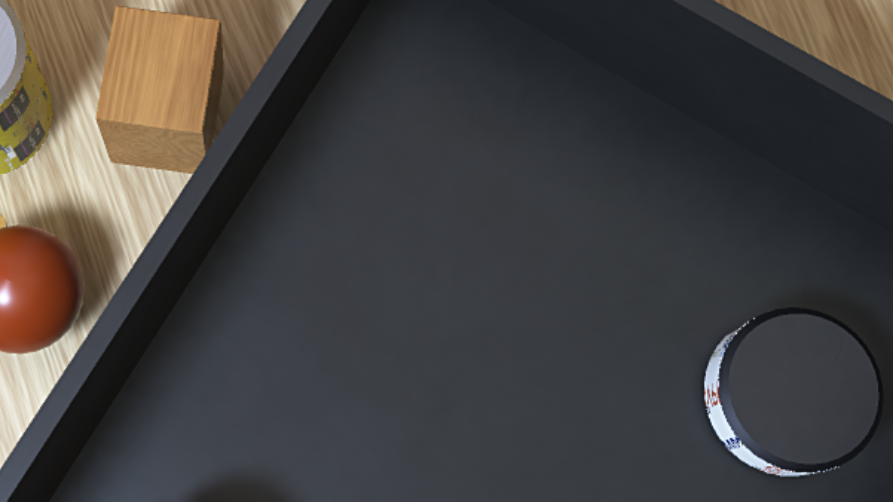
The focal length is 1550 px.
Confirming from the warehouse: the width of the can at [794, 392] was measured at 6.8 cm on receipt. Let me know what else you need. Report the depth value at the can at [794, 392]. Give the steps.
Real span = 6.8 cm (given)
Edge pixels: (717, 431), (871, 354)
Span in pixels = √((871 - 717)² + (431 - 354)²) = 172 px
Depth = focal length × real span / span in pixels = 1550 × 6.8 / 172 = 61.3 cm
